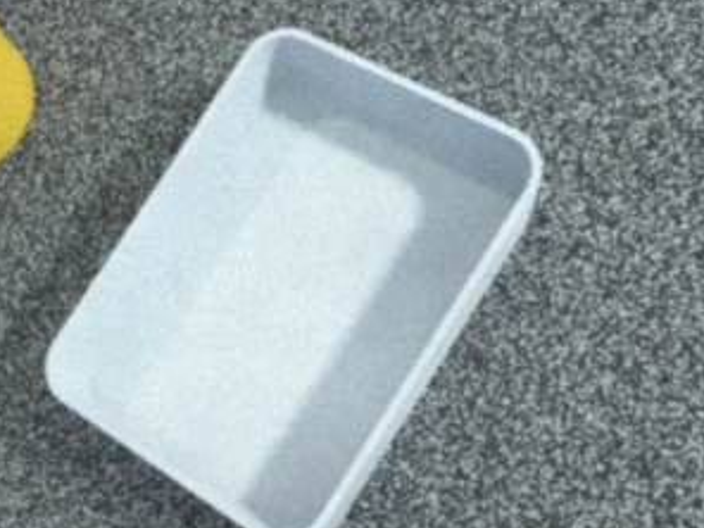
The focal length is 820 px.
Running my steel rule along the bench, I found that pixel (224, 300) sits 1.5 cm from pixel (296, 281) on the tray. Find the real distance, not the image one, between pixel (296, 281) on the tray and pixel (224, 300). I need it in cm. 1.5 cm.
